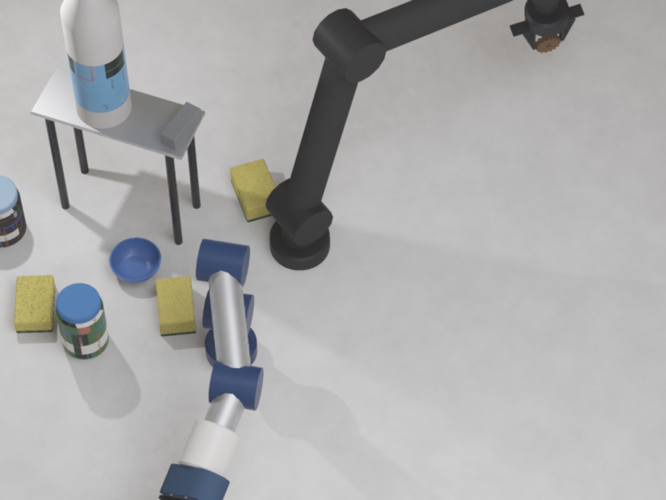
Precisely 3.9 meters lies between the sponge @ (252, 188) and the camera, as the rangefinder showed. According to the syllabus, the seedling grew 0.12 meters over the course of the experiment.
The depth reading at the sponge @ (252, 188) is 3.9 meters.
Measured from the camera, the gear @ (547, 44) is 3.9 meters away.
